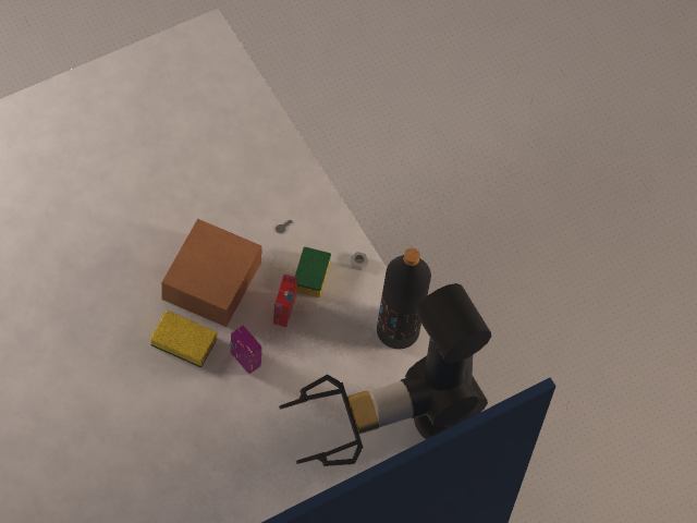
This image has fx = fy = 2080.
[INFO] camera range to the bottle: 4.02 m
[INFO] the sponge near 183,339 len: 0.12 m
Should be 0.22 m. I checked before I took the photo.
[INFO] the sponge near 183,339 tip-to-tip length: 0.22 m
